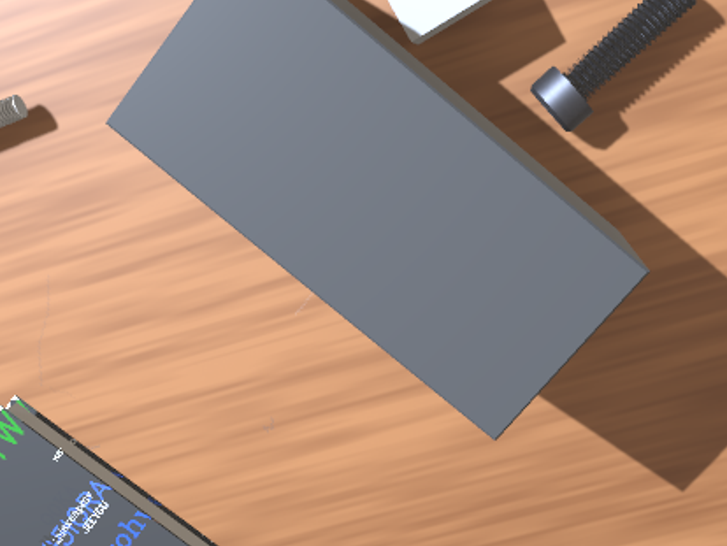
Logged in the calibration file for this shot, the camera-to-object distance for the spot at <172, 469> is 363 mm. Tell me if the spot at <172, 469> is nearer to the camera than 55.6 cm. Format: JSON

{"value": true}

